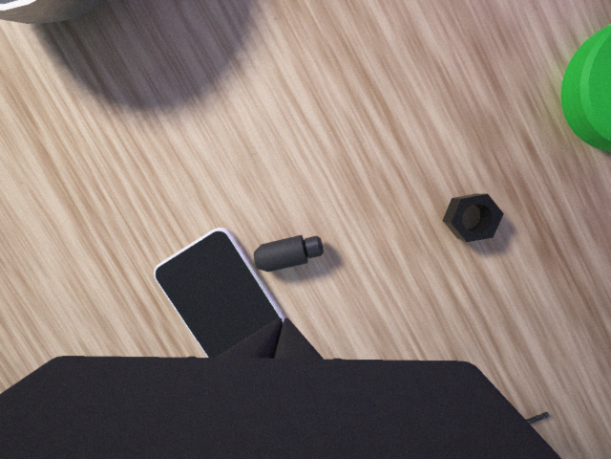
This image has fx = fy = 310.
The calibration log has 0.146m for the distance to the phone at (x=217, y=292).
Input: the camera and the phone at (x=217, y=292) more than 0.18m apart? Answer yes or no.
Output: no
